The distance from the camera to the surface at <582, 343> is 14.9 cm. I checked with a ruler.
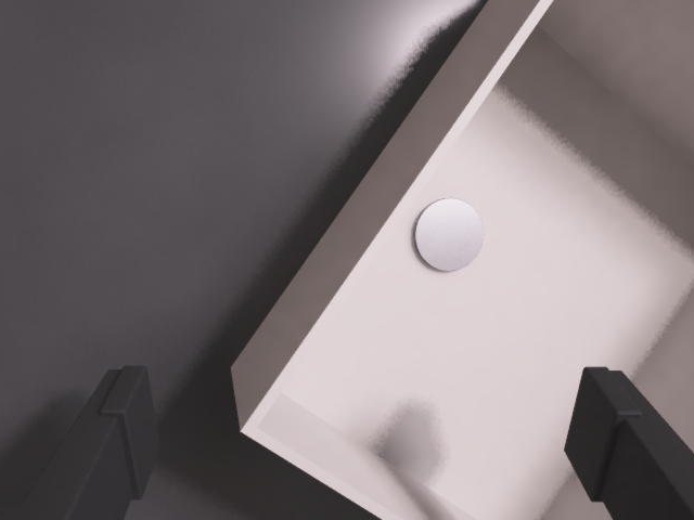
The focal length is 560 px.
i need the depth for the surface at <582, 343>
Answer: According to the information above, 14.9 cm.
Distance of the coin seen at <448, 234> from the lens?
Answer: The camera is 13.6 cm from the coin seen at <448, 234>.
